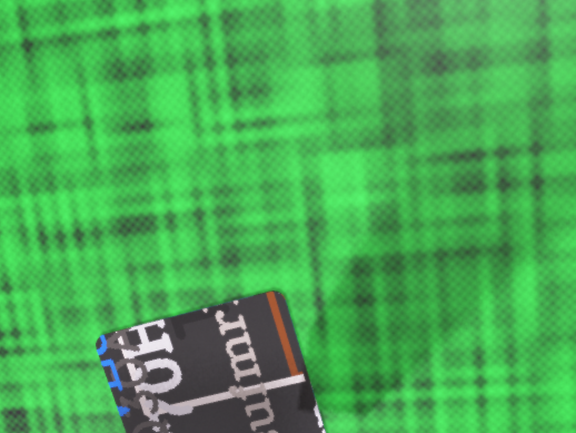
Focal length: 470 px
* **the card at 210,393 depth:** 126 millimetres
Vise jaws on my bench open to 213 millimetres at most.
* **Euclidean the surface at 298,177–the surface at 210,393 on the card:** 62 millimetres
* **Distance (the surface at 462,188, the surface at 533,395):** 55 millimetres
